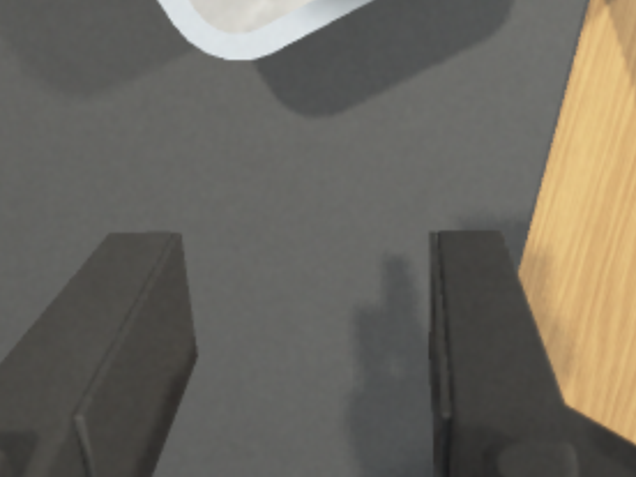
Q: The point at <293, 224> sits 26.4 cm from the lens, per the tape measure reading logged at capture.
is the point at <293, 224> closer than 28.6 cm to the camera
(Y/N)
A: Y.
